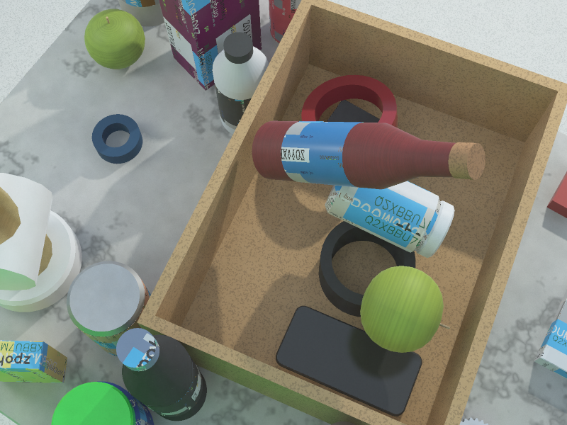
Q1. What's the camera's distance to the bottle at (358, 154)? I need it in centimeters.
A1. 65.4 cm

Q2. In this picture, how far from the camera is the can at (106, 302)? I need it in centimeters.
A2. 70.2 cm

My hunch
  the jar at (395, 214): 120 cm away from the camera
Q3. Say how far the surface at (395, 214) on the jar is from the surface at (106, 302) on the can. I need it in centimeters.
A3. 28.8 cm

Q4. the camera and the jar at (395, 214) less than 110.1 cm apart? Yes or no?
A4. Yes

